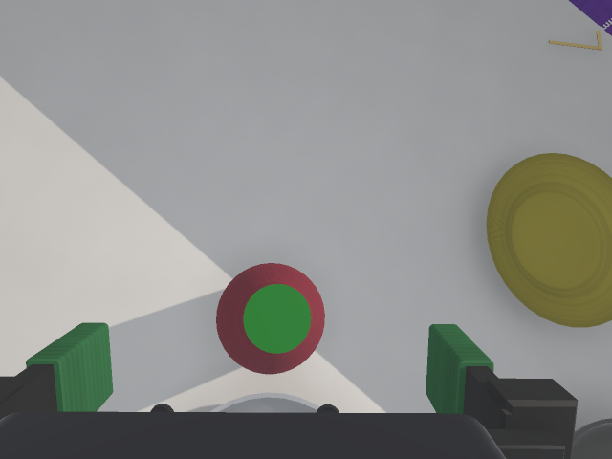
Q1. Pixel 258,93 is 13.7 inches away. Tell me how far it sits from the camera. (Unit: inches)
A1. The stated value is 13.7 inches.

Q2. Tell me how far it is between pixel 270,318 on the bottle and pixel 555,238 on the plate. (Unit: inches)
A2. Straight line: 11.9 inches.

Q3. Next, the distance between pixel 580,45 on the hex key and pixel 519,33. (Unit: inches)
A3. I get 2.6 inches.

